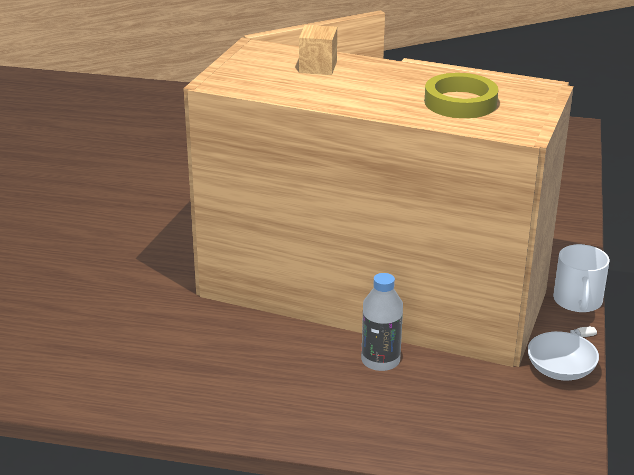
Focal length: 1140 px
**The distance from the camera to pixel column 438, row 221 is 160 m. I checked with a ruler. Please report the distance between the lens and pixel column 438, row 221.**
It looks closer to 162 centimetres, so I'd double-check that 160 m.

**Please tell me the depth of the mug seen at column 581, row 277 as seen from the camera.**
Around 179 centimetres

